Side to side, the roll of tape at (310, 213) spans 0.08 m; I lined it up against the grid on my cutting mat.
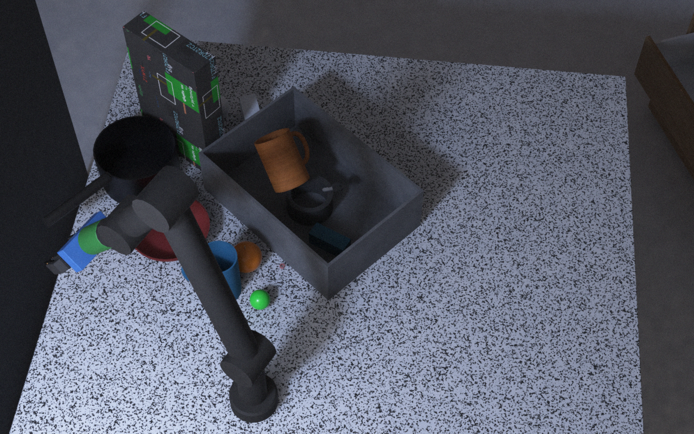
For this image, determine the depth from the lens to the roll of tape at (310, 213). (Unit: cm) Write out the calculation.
True size = 8.0 cm (as stated)
Edge pixels: (286, 200), (333, 200)
Size in pixels = 333 - 286 = 47 px
Focal length ≈ 1110 px
Distance from the camera = focal length × true size / size in pixels = 1110 × 8.0 / 47 = 188.9 cm
